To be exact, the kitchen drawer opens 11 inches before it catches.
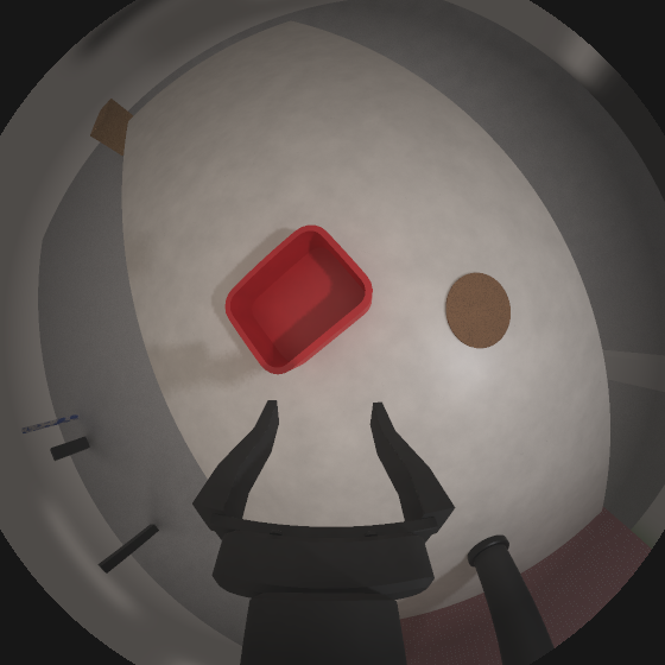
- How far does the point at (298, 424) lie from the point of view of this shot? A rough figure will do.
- 13 inches
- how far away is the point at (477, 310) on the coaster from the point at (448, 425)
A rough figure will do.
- 6 inches
